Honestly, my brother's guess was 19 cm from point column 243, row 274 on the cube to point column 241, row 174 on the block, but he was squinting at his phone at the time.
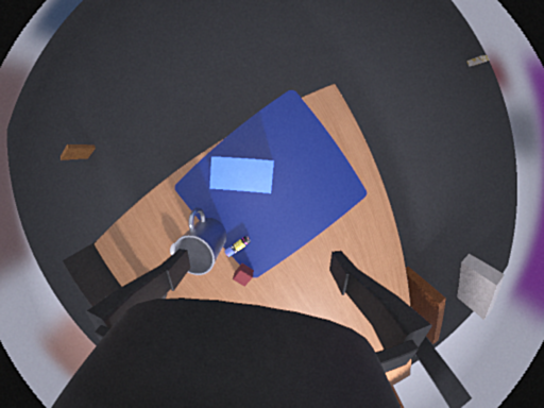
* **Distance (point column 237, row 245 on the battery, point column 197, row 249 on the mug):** 10 cm
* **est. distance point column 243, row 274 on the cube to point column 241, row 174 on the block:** 23 cm
